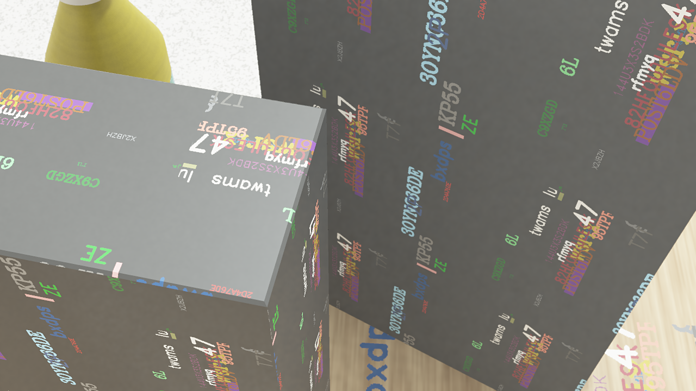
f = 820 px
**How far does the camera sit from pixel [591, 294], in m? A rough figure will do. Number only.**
0.35

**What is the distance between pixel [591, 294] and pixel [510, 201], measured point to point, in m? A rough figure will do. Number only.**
0.06

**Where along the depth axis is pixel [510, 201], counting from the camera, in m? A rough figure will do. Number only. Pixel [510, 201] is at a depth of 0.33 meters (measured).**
0.33

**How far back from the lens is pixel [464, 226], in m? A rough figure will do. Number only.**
0.36

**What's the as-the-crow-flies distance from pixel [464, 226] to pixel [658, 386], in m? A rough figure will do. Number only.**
0.19

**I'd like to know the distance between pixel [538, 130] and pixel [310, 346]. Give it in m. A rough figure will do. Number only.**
0.11

